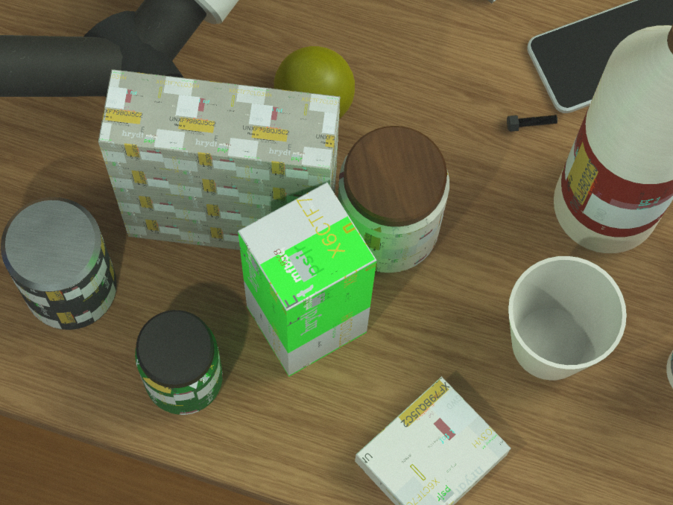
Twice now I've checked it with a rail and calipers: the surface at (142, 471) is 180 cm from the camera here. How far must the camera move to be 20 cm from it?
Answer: 160 cm
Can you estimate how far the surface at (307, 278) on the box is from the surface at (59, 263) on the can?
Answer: 17.5 cm
